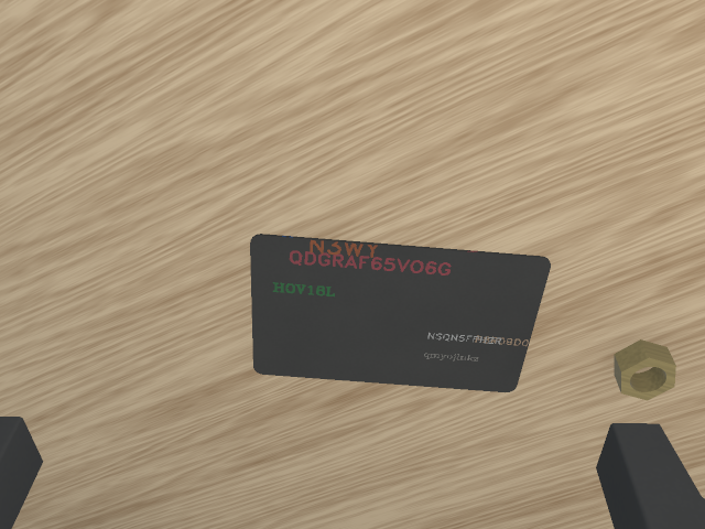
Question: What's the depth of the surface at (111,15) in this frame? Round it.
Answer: The depth is 16 centimetres.

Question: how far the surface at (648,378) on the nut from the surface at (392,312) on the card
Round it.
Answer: Roughly 8 centimetres in a straight line.

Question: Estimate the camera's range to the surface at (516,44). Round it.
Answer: Maybe 16 centimetres.

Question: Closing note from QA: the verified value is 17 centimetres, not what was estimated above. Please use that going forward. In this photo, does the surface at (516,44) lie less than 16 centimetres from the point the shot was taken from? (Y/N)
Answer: N

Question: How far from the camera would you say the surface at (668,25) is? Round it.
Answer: It's 17 centimetres away.

